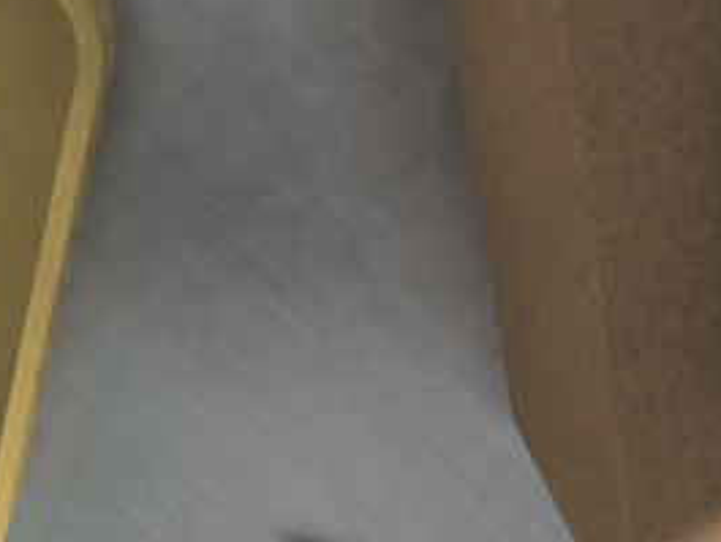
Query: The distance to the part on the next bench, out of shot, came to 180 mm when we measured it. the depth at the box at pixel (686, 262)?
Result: Maybe 163 mm.
